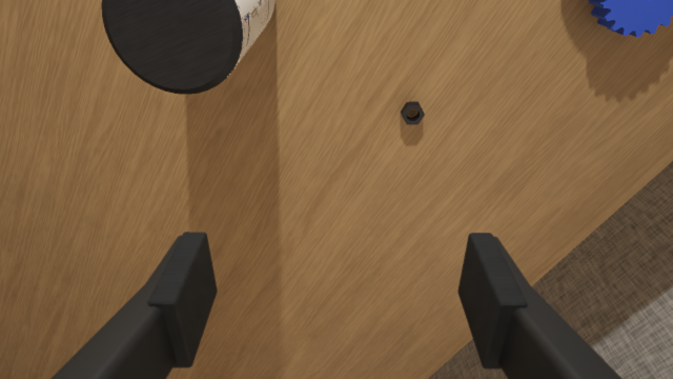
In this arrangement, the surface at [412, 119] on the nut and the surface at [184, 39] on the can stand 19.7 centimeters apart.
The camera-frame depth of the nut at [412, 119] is 35.1 centimeters.
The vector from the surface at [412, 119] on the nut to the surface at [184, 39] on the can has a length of 19.7 centimeters.
